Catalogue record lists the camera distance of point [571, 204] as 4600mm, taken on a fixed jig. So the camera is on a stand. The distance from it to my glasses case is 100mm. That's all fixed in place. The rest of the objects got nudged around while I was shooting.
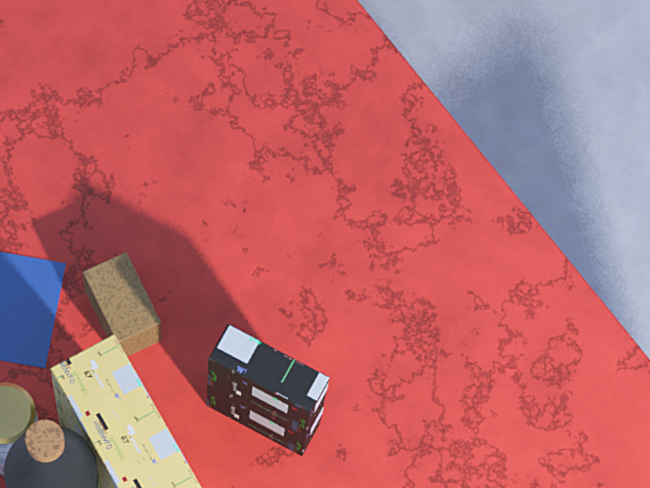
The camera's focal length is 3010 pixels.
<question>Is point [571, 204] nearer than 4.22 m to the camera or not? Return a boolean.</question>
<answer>False</answer>
